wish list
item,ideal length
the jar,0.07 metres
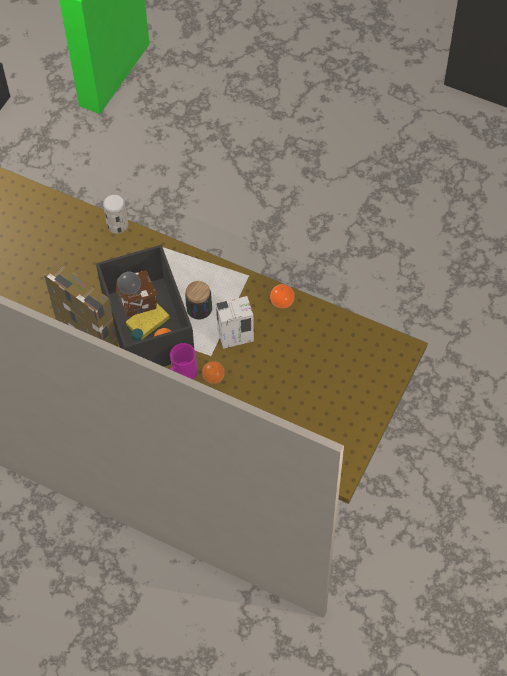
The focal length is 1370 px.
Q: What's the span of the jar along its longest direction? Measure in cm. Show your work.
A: Depth ≈ 403.5 cm
Endpoints: (196, 281), (200, 319)
Apparent size = √((200 - 196)² + (319 - 281)²) = 38 px
Actual size = depth × apparent size / focal length = 403.5 × 38 / 1370 = 11.2 cm
